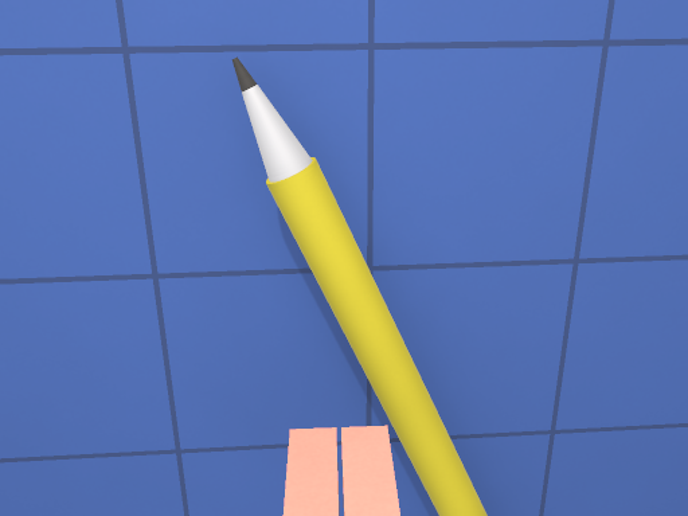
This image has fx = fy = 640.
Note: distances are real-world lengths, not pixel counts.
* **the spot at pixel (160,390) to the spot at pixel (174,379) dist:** 0.4 cm
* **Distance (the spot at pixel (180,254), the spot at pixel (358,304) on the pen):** 3.7 cm
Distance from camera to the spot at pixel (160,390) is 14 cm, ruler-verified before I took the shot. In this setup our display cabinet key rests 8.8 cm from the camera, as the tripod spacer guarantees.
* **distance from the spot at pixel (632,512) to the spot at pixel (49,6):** 17.3 cm
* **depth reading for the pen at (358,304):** 12.4 cm
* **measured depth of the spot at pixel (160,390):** 14 cm
